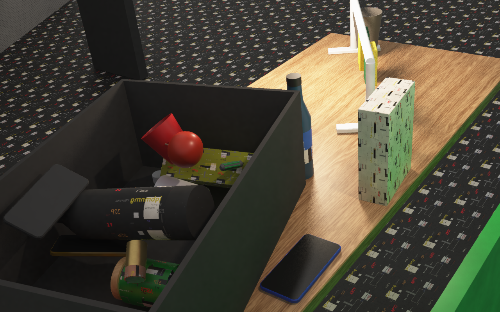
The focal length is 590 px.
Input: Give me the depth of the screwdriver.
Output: 1.118 metres
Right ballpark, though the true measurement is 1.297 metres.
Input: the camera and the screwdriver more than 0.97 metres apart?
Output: yes
